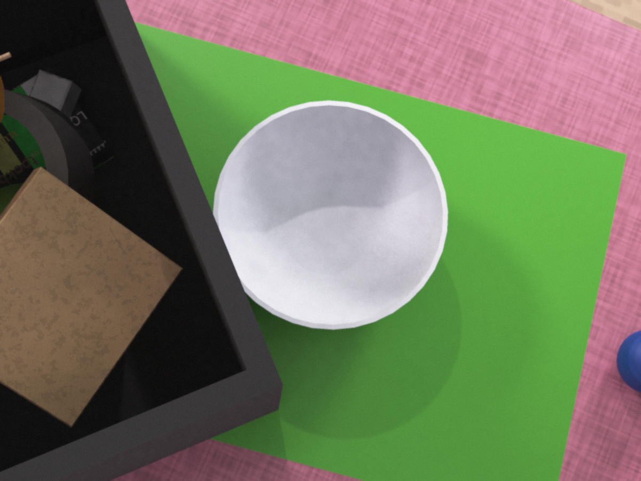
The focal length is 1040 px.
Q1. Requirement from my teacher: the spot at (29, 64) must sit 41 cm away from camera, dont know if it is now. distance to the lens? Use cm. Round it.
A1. It's about 72 cm away.

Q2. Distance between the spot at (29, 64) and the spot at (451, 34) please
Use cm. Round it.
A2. Roughly 30 cm in a straight line.

